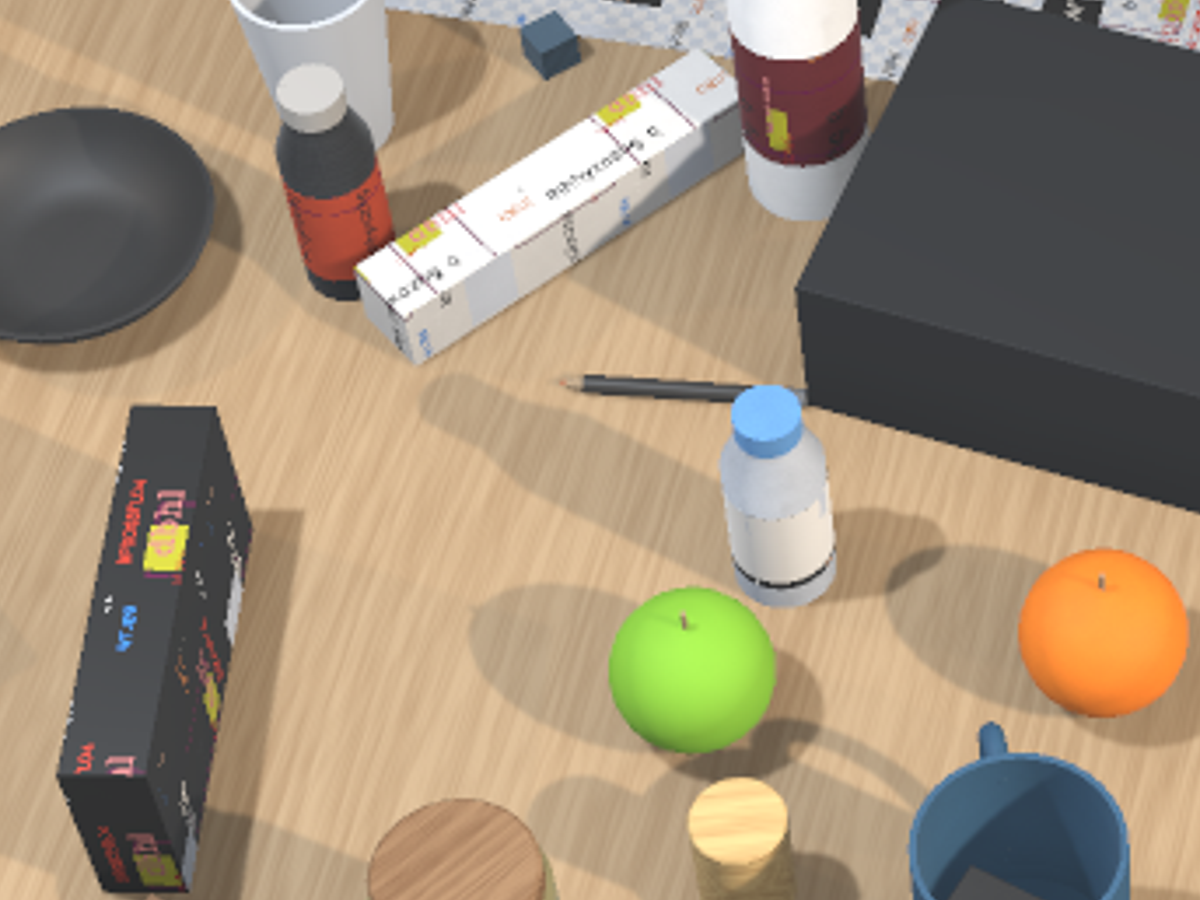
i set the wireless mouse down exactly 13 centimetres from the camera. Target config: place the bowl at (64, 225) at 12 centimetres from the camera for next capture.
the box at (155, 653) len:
21 centimetres
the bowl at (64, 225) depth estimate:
198 centimetres
